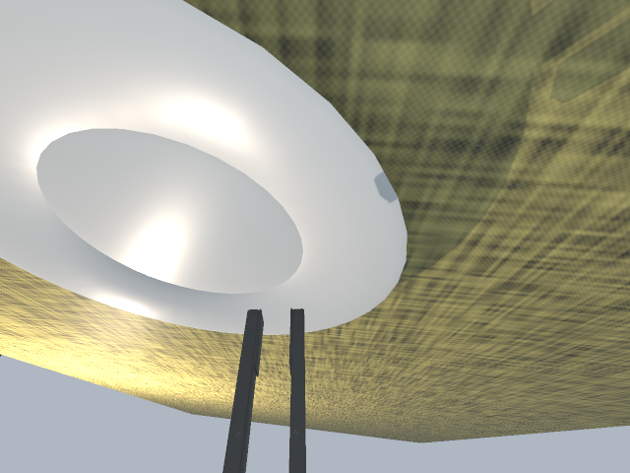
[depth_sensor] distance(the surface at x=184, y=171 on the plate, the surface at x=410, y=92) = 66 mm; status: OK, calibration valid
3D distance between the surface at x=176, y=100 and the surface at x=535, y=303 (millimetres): 163
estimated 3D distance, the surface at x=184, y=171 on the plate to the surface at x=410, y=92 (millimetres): 66
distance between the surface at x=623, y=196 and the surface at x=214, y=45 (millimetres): 112
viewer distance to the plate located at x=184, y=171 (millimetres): 85
